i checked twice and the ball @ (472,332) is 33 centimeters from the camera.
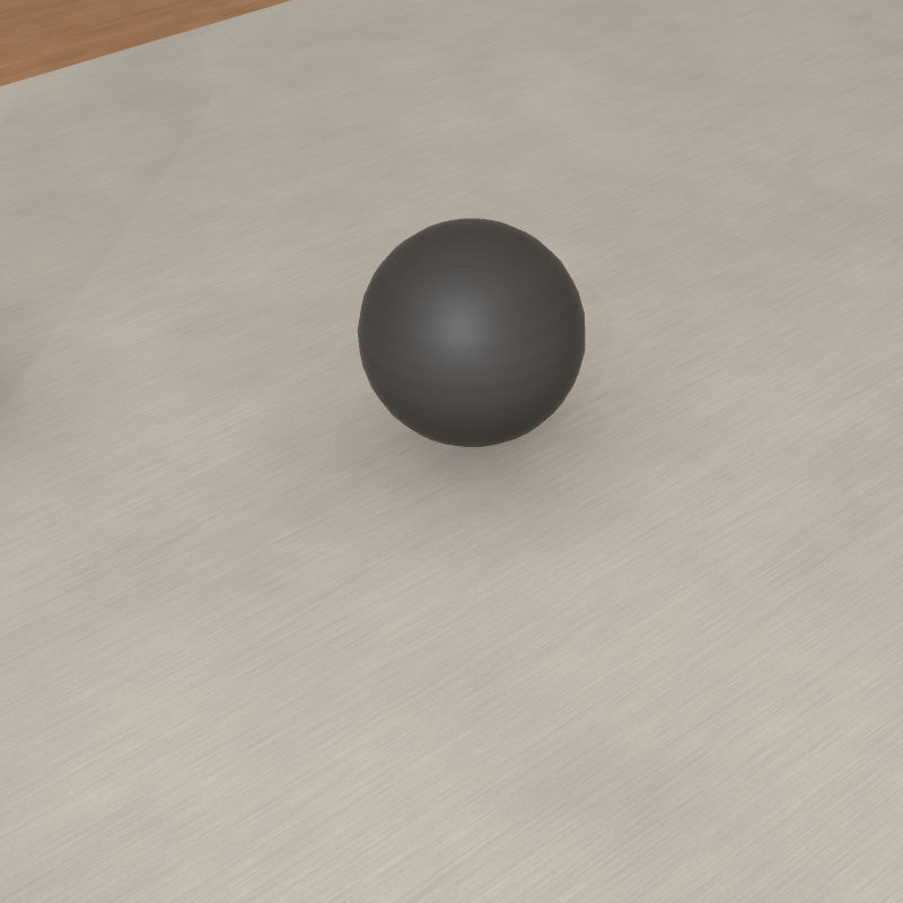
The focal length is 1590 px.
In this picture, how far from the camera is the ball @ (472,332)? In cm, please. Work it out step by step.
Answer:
Depth = 33.0 cm, as given
There's nothing to calculate: the depth is 33.0 cm.
